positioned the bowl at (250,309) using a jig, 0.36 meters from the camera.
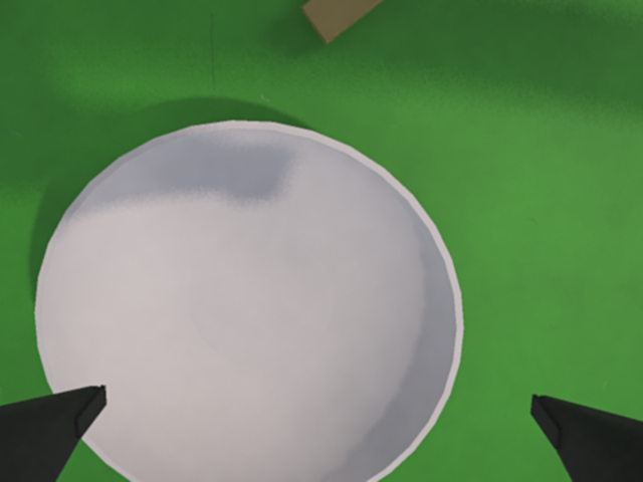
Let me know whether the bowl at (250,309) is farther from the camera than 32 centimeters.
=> Yes.
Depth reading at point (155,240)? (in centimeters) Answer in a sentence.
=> The camera sees point (155,240) at a depth of 34.1 centimeters.
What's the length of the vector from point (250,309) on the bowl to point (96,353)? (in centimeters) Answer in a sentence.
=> The straight-line distance between point (250,309) on the bowl and point (96,353) is 9.3 centimeters.
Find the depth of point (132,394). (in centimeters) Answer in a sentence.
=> Seen from the camera, point (132,394) lies at a depth of 35 centimeters.
